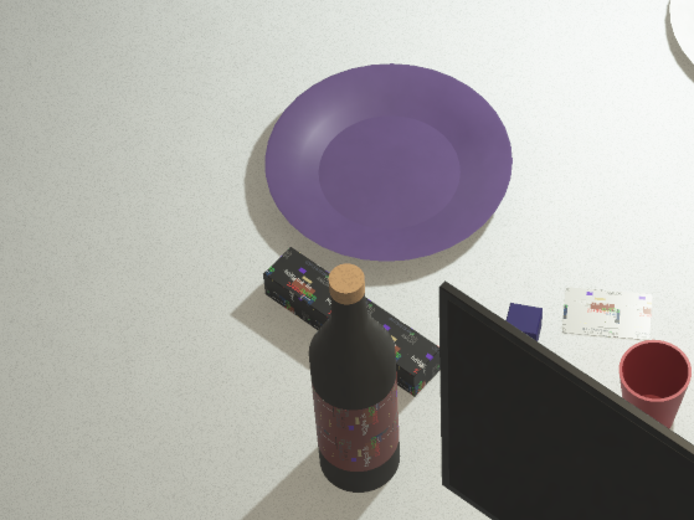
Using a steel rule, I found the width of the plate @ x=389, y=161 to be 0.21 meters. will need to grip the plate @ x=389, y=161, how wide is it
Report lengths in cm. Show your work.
Real size = 21.0 cm (as stated)
No estimate is needed, so the answer is 21.0 cm.
